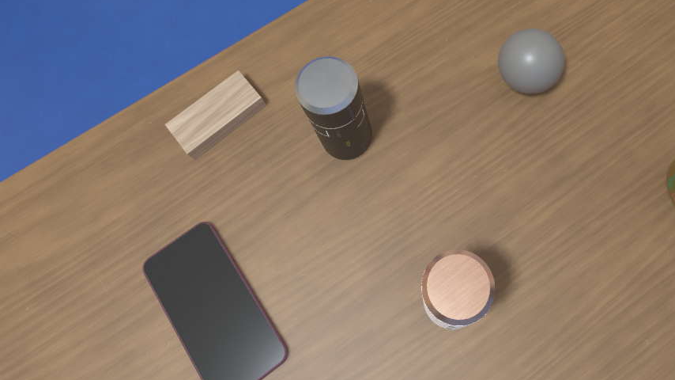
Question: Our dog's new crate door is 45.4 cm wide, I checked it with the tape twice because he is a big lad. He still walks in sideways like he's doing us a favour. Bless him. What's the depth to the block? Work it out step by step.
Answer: Actual size ≈ 4.7 cm
Edge pixels: (202, 97), (229, 133)
Apparent size = √((229 - 202)² + (133 - 97)²) = 45 px
Focal length ≈ 570 px
Distance from the camera = focal length × actual size / apparent size = 570 × 4.7 / 45 = 59.5 cm
